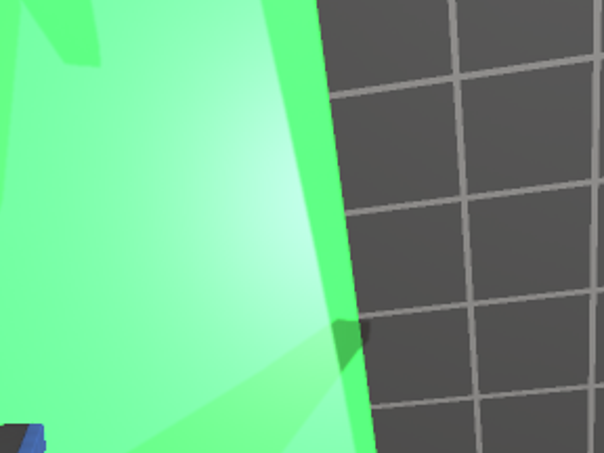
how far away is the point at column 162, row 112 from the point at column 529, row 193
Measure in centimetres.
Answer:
It's about 7 centimetres.
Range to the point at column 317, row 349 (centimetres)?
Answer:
Looks like 16.6 centimetres.
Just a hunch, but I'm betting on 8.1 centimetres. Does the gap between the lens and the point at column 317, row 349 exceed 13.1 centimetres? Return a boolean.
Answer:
true
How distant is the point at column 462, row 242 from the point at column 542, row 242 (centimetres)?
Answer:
roughly 1.5 centimetres
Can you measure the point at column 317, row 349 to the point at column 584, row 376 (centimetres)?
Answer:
5.5 centimetres or so.
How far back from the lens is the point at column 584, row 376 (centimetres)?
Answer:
Looks like 16.9 centimetres.
